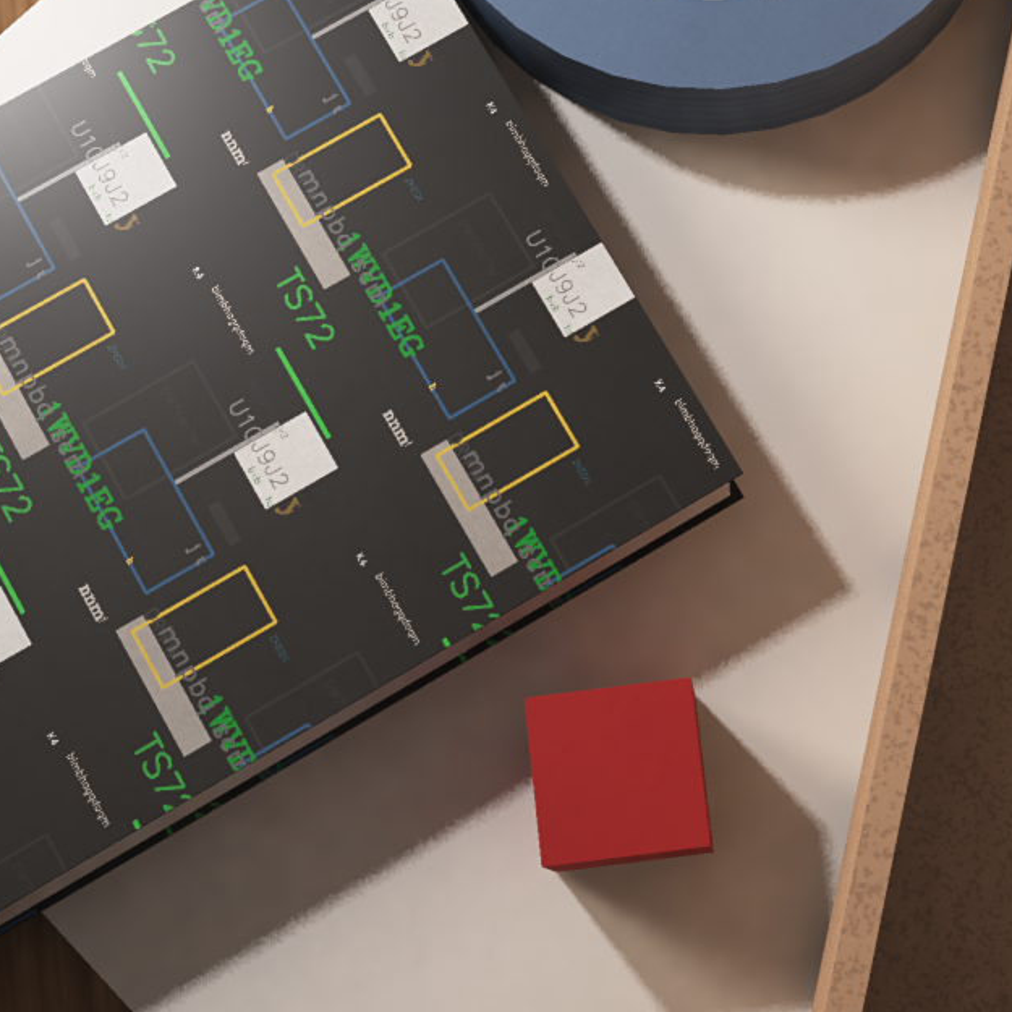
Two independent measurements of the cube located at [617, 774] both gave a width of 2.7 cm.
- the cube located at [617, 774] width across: 2.7 cm
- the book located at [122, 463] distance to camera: 39.4 cm
